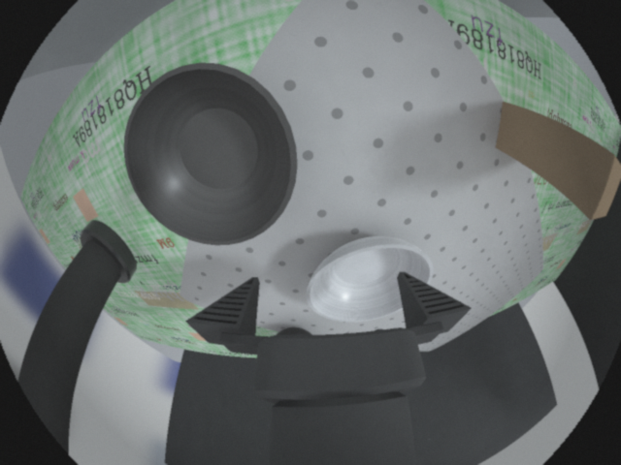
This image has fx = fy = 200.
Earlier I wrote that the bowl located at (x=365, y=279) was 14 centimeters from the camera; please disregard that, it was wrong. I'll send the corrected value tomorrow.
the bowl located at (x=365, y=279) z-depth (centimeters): 19
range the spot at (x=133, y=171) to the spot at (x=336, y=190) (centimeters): 13
